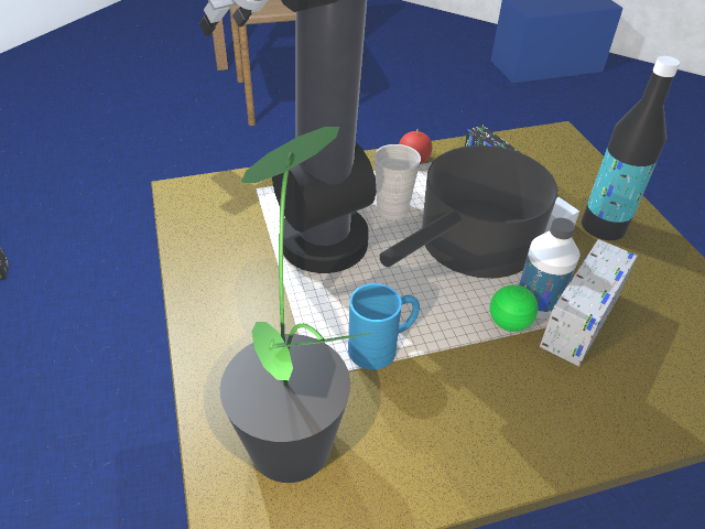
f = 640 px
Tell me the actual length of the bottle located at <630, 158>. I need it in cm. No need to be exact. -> 30
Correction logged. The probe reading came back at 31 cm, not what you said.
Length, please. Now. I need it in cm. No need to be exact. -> 31
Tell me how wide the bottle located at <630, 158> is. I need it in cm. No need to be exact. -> 8
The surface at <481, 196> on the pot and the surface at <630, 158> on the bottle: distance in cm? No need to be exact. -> 26
